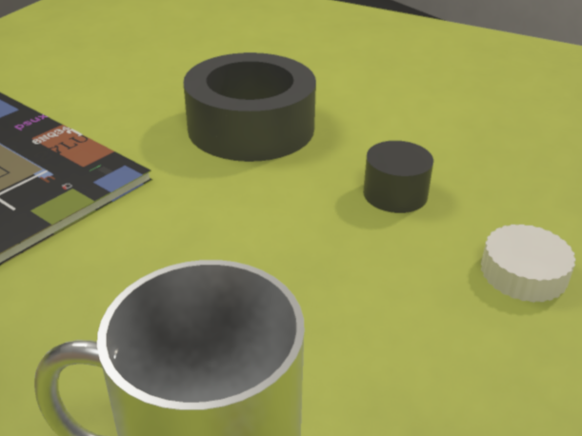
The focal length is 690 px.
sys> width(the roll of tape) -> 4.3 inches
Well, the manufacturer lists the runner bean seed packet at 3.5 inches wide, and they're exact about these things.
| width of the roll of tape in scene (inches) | 4.3 |
